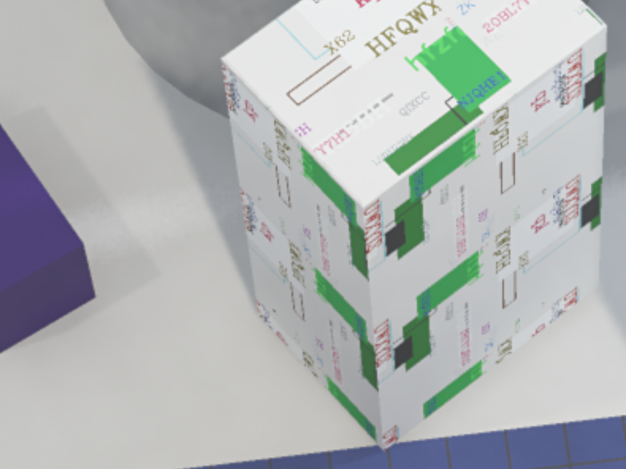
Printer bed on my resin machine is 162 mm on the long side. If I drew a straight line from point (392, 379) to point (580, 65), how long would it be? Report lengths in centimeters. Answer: They're about 14.1cm apart.
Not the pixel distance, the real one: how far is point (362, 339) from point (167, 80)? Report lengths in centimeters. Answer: 18cm or so.
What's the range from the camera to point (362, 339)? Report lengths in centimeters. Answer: 125.2cm.
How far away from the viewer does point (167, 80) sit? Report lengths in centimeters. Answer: It's 139.2cm away.
